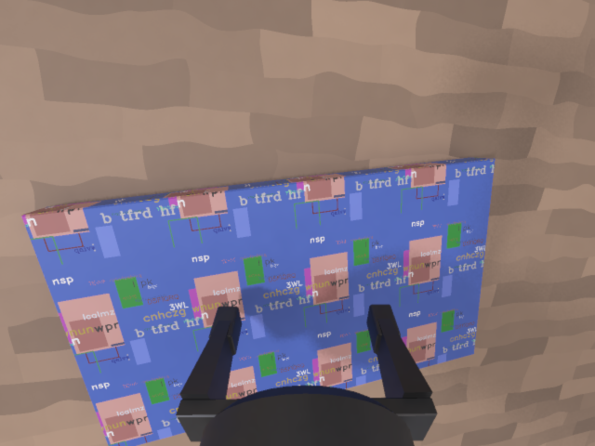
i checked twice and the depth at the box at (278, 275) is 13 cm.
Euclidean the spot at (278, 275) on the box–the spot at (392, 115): 9.7 cm
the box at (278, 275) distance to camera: 13 cm
